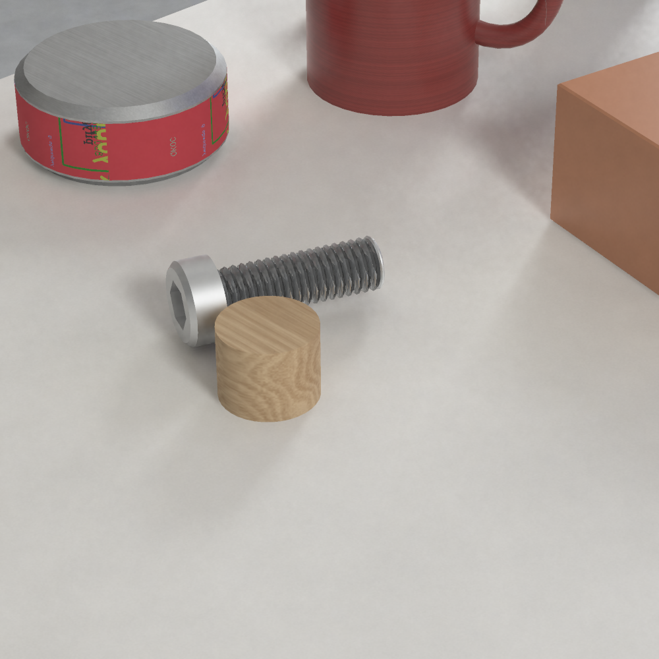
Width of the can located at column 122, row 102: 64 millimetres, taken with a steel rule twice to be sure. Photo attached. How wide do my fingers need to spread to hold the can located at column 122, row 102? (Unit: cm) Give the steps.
Actual size ≈ 6.4 cm (as stated)
There's nothing to calculate: the width is 6.4 cm.
